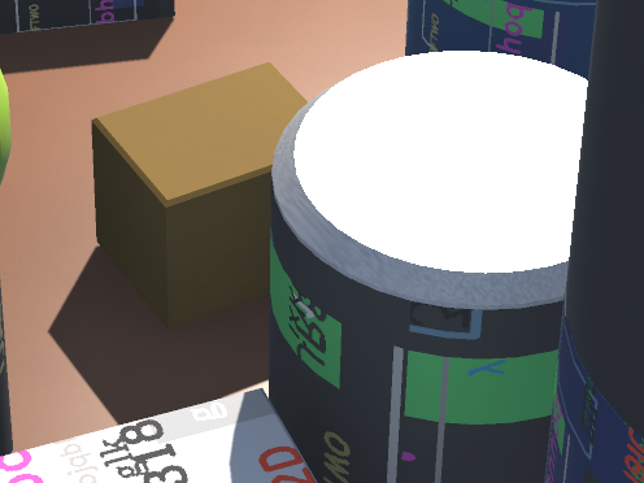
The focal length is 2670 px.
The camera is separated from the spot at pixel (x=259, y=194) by 23.8 in.
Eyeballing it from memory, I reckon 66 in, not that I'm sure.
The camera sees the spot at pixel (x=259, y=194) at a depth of 23.8 in.
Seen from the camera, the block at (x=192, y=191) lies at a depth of 23.4 in.
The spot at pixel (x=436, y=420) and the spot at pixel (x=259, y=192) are 5.3 in apart.
